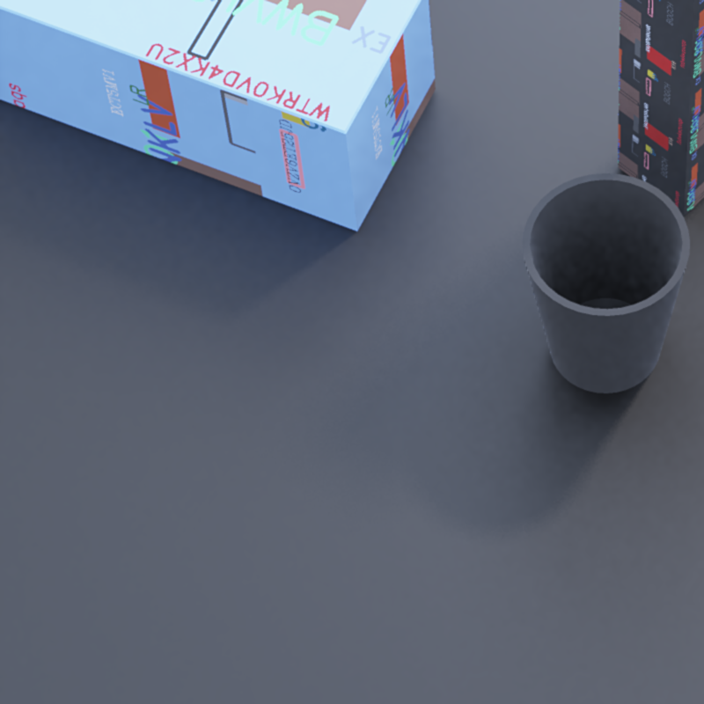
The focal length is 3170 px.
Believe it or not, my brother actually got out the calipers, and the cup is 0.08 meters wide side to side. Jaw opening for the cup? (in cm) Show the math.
Real span ~ 8.0 cm (your figure)
Answer: 8.0 cm
